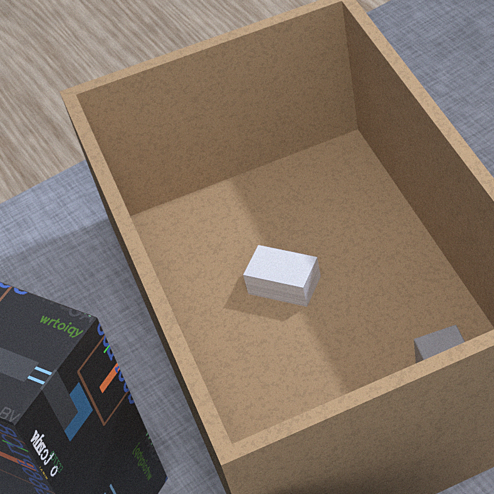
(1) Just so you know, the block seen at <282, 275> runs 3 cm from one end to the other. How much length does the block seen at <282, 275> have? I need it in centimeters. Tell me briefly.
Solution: The true length of the block seen at <282, 275>, not its pixel size, is 3 cm.
